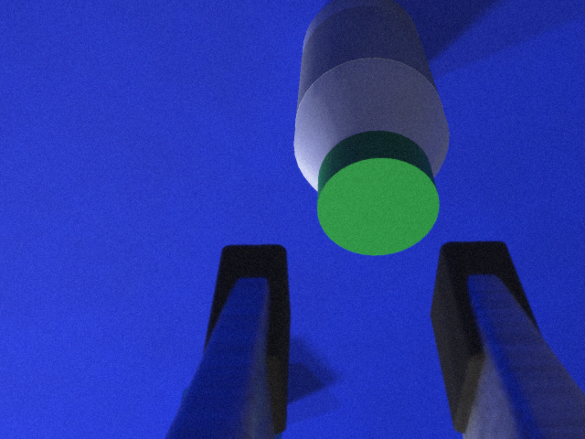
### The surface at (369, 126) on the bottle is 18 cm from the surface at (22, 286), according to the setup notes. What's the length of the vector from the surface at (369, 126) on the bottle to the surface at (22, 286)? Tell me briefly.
18 cm

